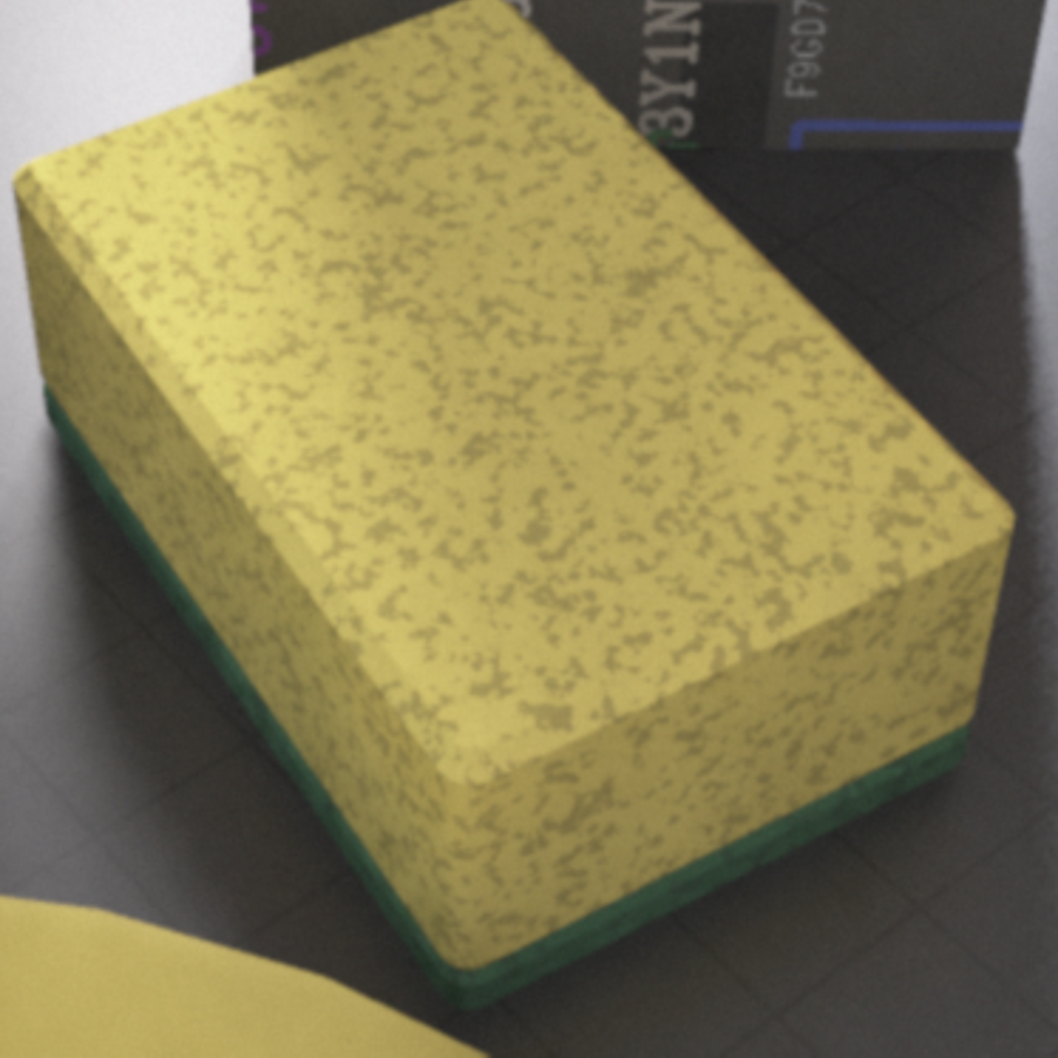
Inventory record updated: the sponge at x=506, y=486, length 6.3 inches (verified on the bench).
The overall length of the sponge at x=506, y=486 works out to 6.3 inches.
